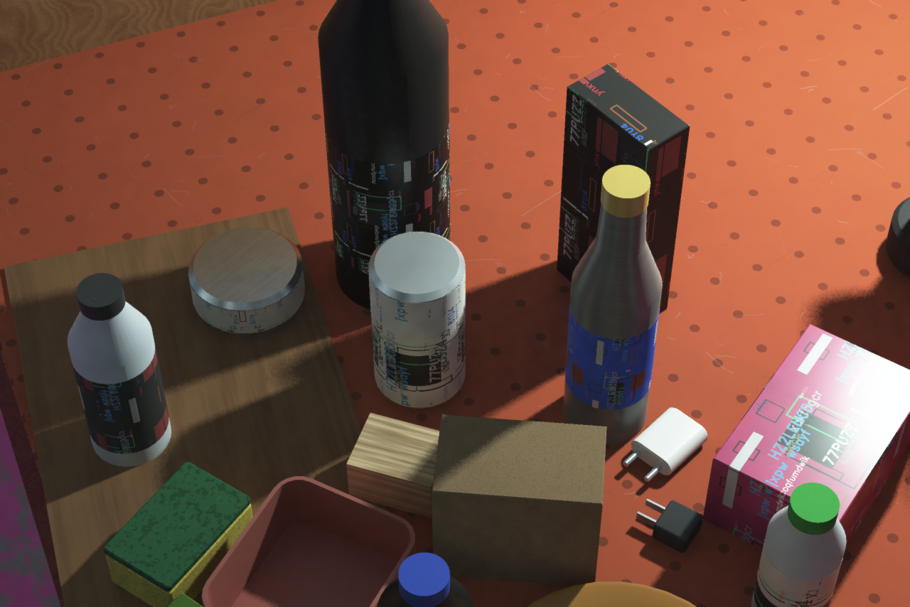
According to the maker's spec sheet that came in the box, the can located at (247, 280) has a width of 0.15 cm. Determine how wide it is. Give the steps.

0.15 cm can't be right, so I'll go by the picture.
Depth ≈ 134.4 cm
Endpoints: (190, 289), (303, 272)
Size in pixels = √((303 - 190)² + (289 - 272)²) = 114 px
Focal length ≈ 1820 px
Physical size = depth × size in pixels / focal length = 134.4 × 114 / 1820 = 8.4 cm
